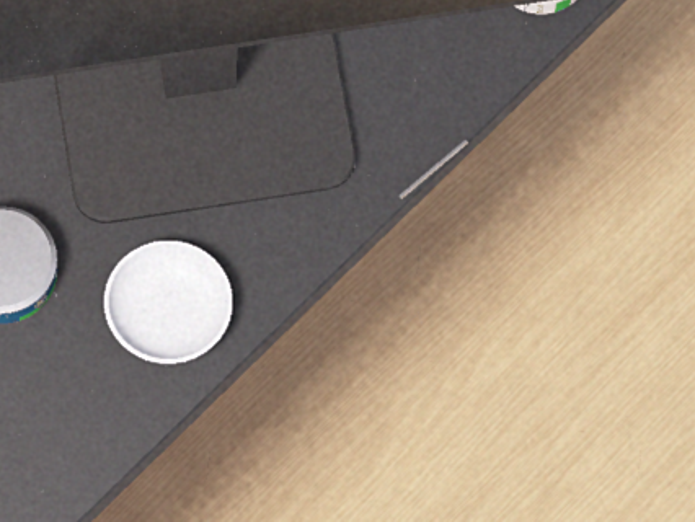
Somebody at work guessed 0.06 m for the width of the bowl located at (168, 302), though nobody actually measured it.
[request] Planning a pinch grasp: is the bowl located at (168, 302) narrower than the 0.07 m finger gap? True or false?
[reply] false
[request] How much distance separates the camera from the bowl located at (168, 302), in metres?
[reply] roughly 4.11 m
